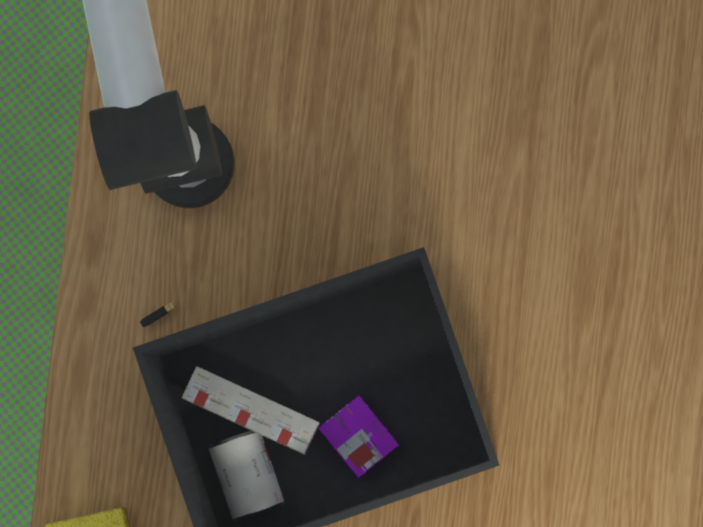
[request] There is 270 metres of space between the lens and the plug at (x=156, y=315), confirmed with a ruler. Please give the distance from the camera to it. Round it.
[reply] I think there's been a mix-up: it looks like 3.9 metres, not 270 metres.
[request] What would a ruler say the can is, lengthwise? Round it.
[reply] 0.1 metres
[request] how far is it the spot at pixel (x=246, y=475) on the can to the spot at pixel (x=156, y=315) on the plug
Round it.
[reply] 0.3 metres
